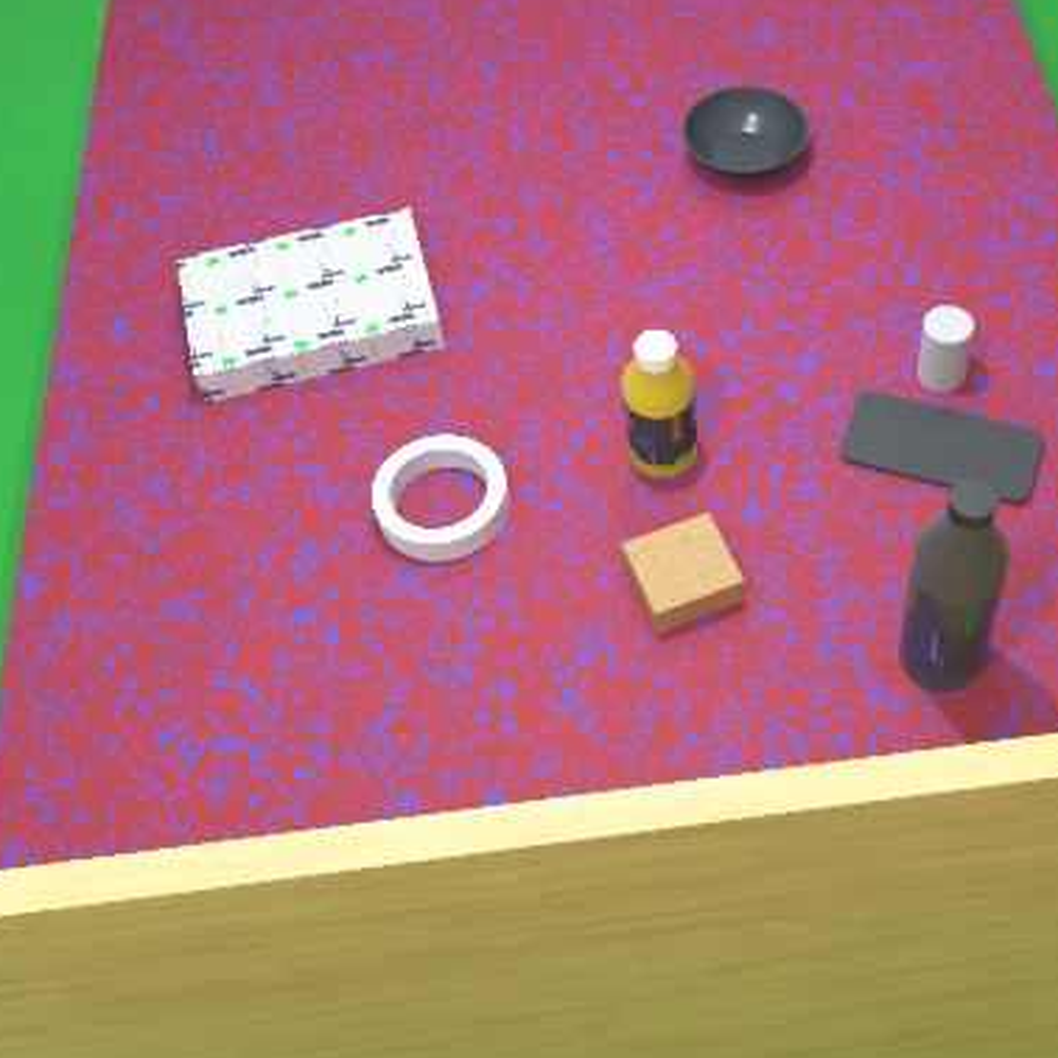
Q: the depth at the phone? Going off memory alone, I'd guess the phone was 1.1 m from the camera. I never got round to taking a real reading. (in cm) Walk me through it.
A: True size ≈ 14.9 cm
Opposite edges: (849, 423), (1034, 469)
Apparent size = √((1034 − 849)² + (469 − 423)²) = 191 px
Focal length ≈ 1530 px
Depth = focal length × true size / apparent size = 1530 × 14.9 / 191 = 119.4 cm
